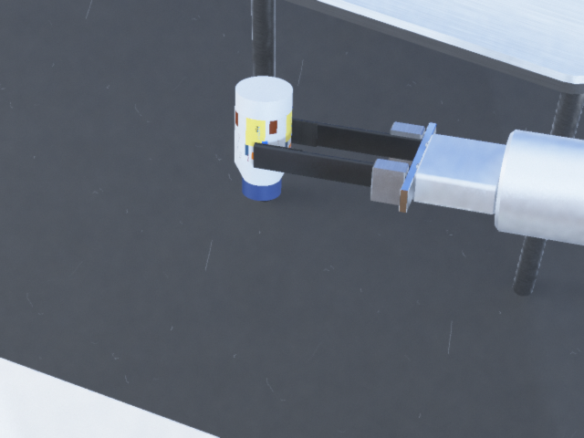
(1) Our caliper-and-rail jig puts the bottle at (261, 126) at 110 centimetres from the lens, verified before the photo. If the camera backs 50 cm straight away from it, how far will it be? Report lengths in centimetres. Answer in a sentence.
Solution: That comes to 160 cm.
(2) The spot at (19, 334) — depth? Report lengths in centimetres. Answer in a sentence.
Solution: The depth is 197.2 cm.
